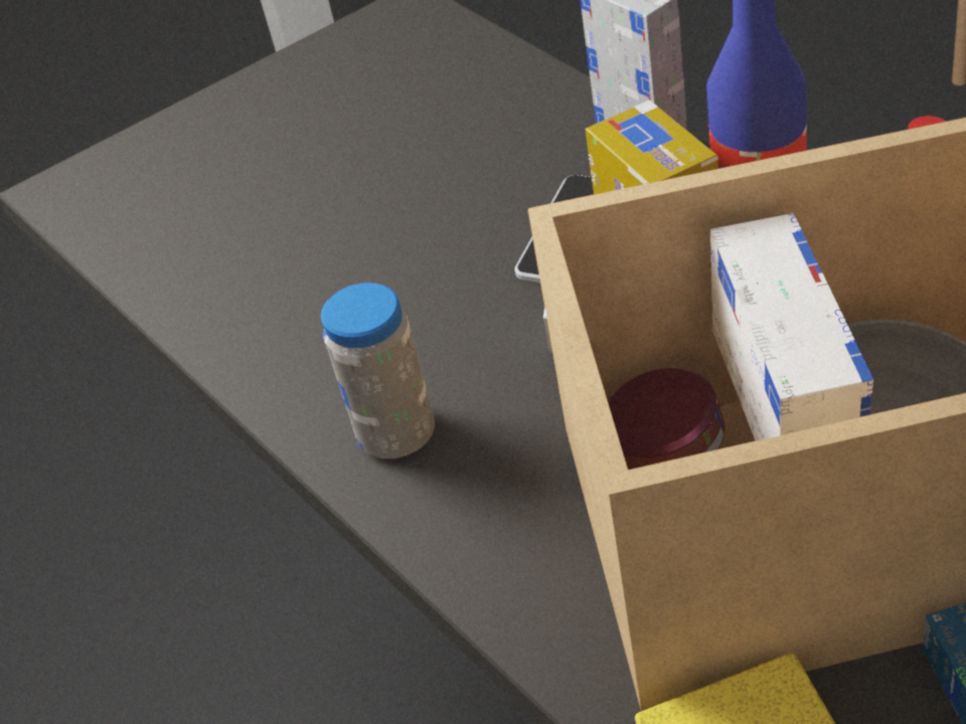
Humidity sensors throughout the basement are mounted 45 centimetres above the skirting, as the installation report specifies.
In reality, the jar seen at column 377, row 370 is 6 centimetres wide.
